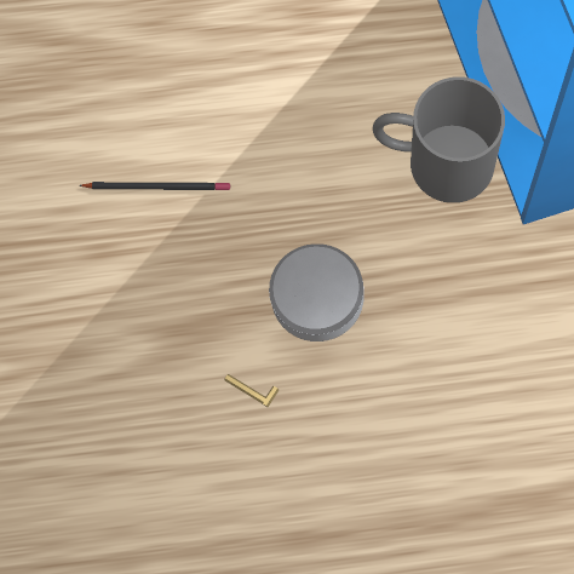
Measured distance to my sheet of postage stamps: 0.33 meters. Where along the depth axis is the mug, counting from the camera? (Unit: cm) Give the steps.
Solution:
Real size: about 10.8 cm
Edge pixels: (411, 171), (495, 96)
Size in pixels = sqrt((495 - 411)^2 + (171 - 96)^2) = 113 px
Focal length: about 1310 px
Distance from the camera = focal length * real size / size in pixels = 1310 * 10.8 / 113 = 125.2 cm
